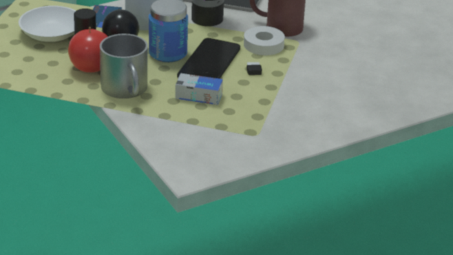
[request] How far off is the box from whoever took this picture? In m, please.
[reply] ~1.75 m
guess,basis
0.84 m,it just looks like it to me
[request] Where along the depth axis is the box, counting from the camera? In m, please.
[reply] ~1.75 m
